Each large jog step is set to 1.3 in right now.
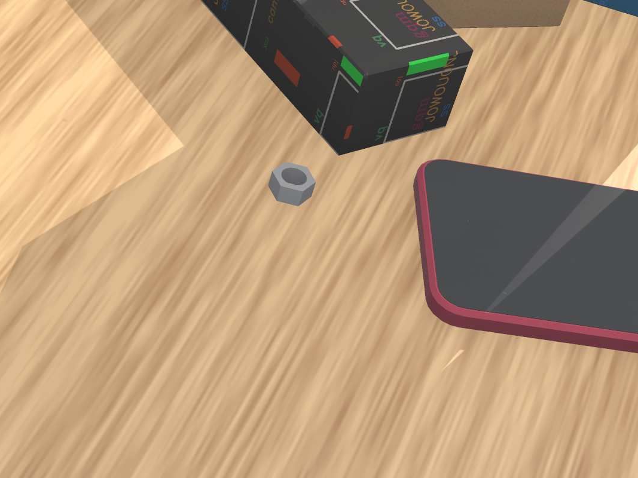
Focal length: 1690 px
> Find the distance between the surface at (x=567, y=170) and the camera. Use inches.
23.7 in
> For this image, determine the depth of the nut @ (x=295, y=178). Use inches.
22.1 in
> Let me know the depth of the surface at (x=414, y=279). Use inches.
21.3 in
